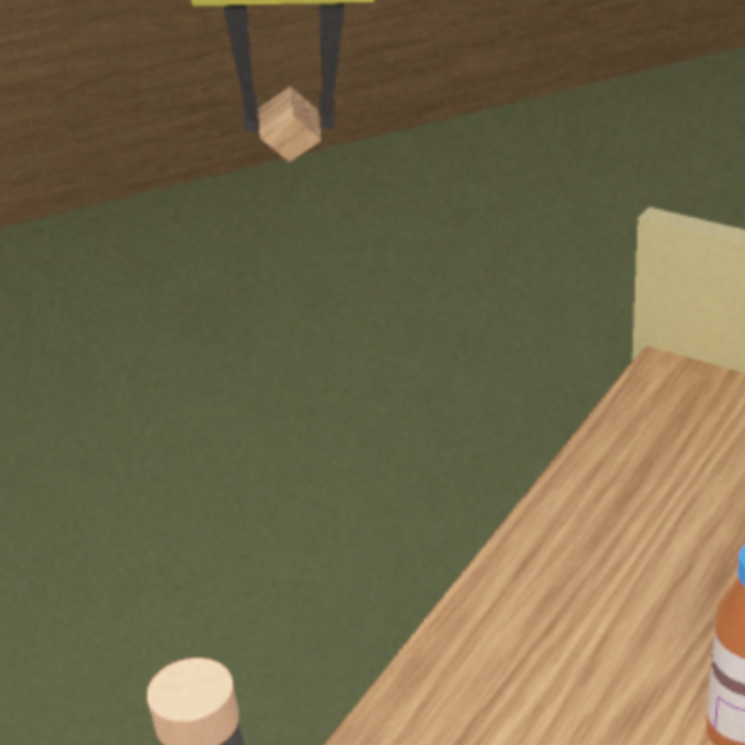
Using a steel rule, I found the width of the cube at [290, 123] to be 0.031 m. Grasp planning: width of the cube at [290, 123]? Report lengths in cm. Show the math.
Real span = 3.1 cm (given)
There's nothing to calculate: the width is 3.1 cm.
